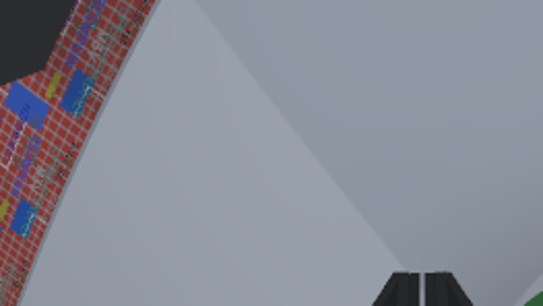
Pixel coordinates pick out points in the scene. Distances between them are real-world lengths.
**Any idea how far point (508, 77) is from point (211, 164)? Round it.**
Between point (508, 77) and point (211, 164), the distance is 0.08 m.

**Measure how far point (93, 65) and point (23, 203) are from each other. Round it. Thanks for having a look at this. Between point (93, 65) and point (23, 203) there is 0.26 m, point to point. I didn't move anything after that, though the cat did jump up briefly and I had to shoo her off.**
A straight line from point (93, 65) to point (23, 203) would be 0.26 m long.

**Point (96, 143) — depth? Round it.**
The distance between the lens and point (96, 143) is 0.18 m.

